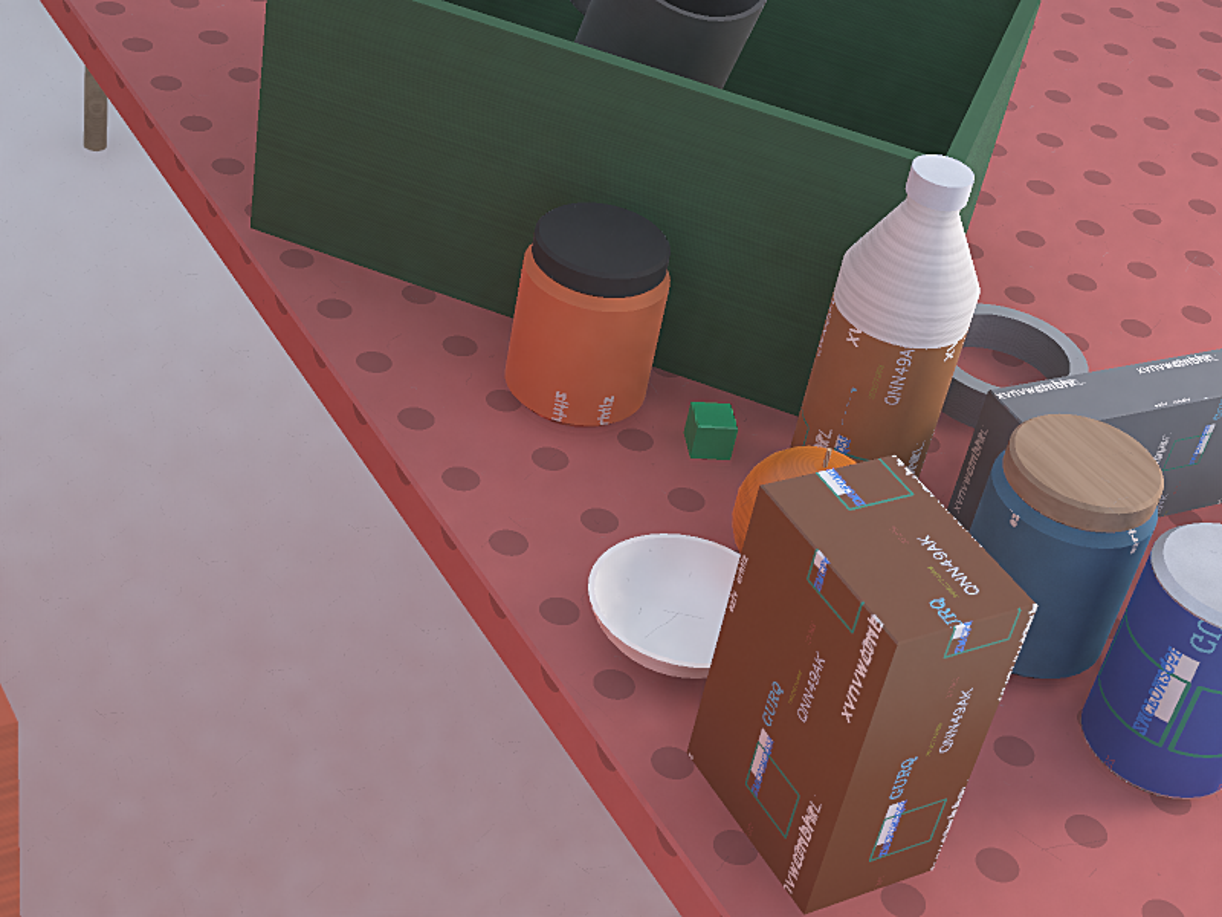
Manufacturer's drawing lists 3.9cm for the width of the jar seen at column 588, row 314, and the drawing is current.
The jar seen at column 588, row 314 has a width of 3.9cm.
